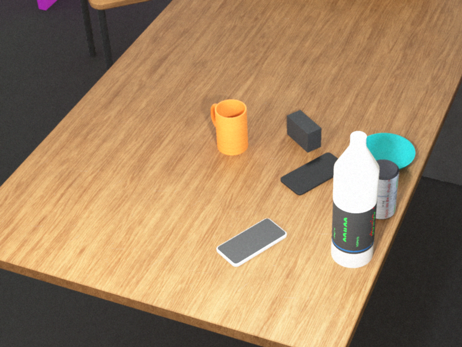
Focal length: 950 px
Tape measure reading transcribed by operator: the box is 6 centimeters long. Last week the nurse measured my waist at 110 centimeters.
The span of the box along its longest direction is 6 centimeters.
